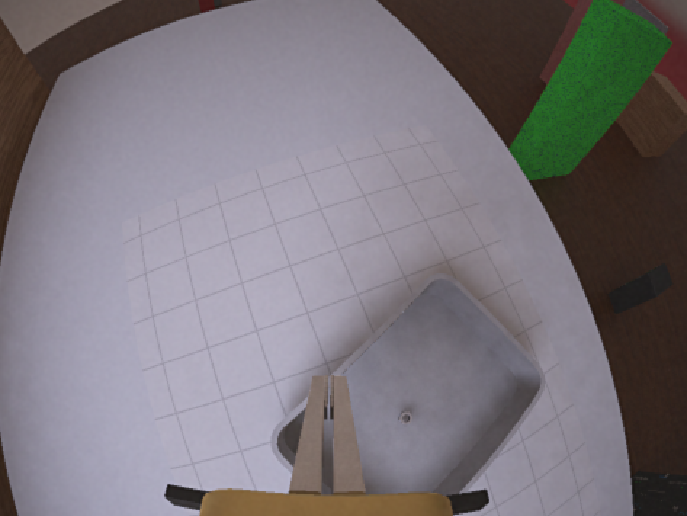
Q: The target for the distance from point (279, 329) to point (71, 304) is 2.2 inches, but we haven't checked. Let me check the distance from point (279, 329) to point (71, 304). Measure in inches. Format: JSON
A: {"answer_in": 9.1}
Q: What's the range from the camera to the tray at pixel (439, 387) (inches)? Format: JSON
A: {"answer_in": 9.7}
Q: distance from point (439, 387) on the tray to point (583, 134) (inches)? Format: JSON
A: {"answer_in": 56.4}
